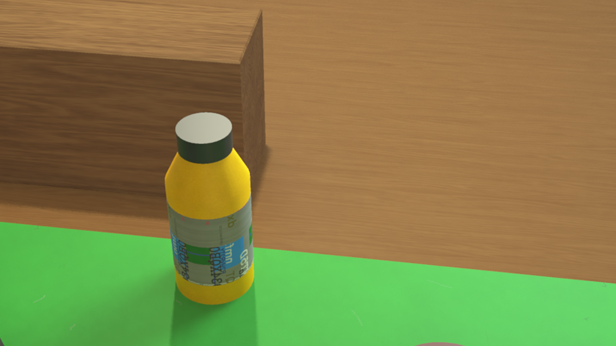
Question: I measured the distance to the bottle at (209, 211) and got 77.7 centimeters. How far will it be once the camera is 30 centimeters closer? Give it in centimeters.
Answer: 47.7 centimeters

